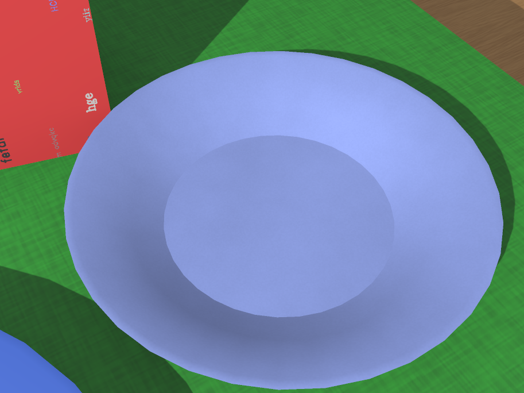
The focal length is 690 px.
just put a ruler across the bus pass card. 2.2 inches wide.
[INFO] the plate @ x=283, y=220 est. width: 6.2 inches
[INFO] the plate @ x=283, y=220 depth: 10.6 inches
